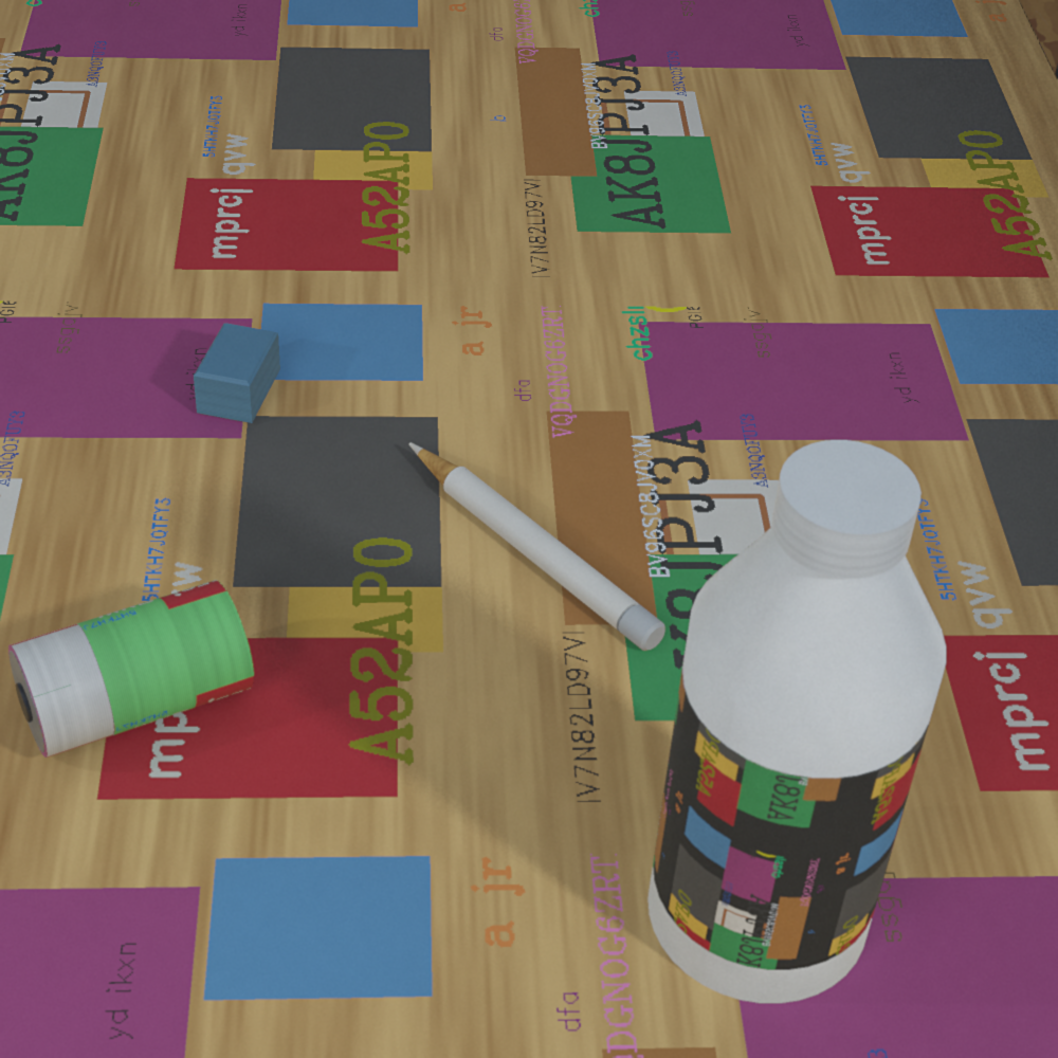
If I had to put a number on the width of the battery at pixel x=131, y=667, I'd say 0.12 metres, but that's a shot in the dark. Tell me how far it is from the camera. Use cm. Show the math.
True size ~ 3.2 cm
Edges: (114, 612), (150, 721)
Size in pixels = sqrt((150 - 114)**2 + (721 - 612)**2) = 115 px
Focal length ~ 1910 px
Distance from the camera = focal length * true size / size in pixels = 1910 * 3.2 / 115 = 53.1 cm
